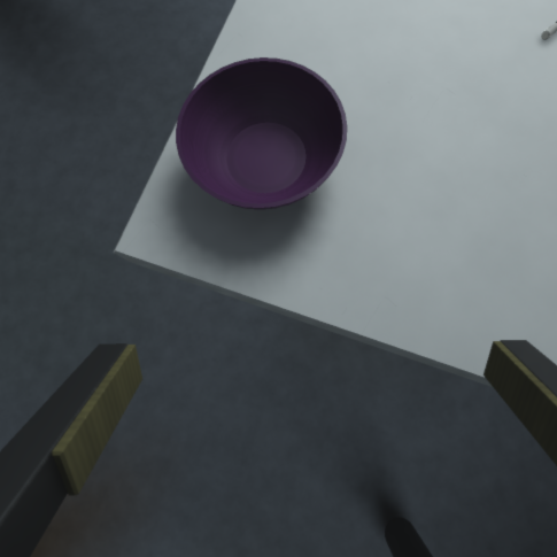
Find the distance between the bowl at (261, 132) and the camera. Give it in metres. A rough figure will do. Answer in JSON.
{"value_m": 0.27}
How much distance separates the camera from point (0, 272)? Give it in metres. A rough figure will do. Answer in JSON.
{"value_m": 1.23}
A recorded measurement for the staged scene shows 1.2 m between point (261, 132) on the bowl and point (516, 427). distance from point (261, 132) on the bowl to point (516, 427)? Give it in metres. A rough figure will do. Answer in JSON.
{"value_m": 1.2}
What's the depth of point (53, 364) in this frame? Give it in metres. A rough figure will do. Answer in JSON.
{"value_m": 1.16}
